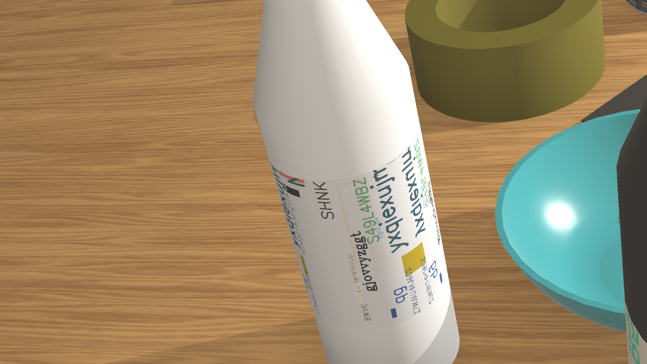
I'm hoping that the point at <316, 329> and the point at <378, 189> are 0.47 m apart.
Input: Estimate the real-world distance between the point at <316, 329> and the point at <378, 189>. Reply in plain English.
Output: Straight-line distance, the point at <316, 329> to the point at <378, 189>: 0.125 m.
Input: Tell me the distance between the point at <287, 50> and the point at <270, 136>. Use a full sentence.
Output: Measured point to point, the point at <287, 50> and the point at <270, 136> are 0.037 m apart.
